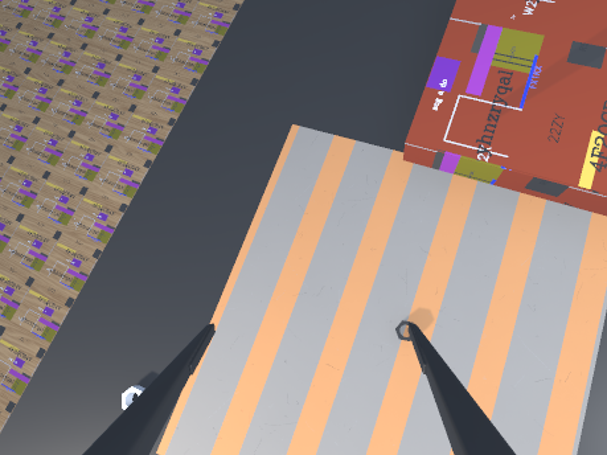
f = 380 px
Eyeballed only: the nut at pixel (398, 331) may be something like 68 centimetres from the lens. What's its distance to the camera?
25.4 centimetres.
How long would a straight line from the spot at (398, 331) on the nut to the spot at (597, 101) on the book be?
20.9 centimetres.
